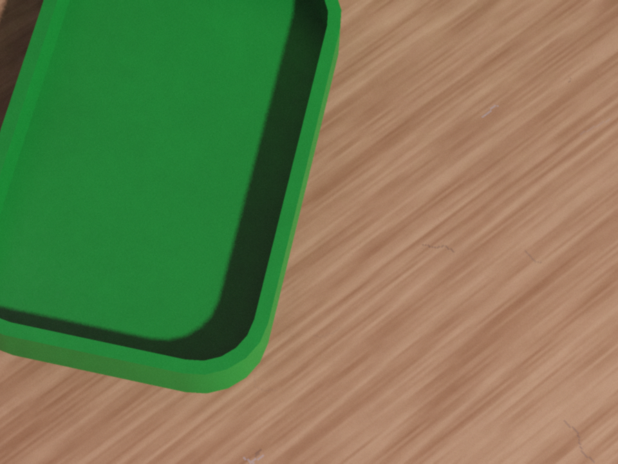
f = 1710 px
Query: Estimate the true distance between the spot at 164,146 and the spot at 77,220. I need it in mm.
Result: about 43 millimetres
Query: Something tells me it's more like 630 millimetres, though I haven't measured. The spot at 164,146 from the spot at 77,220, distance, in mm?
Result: about 43 millimetres
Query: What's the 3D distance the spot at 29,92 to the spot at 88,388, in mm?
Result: about 111 millimetres
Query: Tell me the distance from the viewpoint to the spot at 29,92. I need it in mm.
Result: about 619 millimetres
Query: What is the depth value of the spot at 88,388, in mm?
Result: about 589 millimetres
